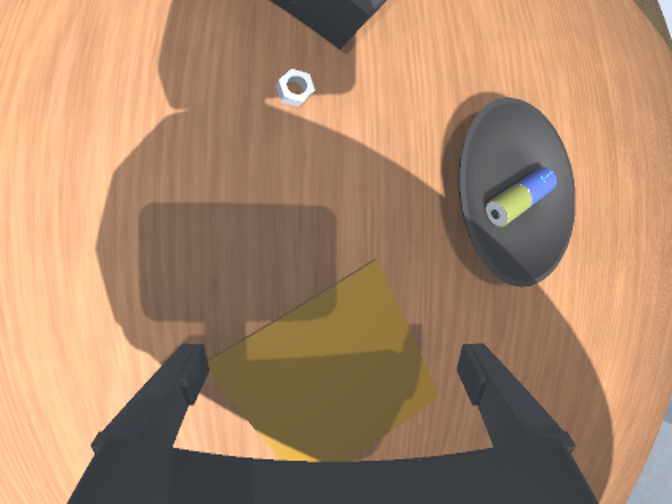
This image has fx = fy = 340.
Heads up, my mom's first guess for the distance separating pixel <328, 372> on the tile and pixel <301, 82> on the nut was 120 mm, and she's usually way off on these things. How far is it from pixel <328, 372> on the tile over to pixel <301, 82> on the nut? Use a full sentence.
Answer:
As the crow flies, pixel <328, 372> on the tile to pixel <301, 82> on the nut is 121 mm.
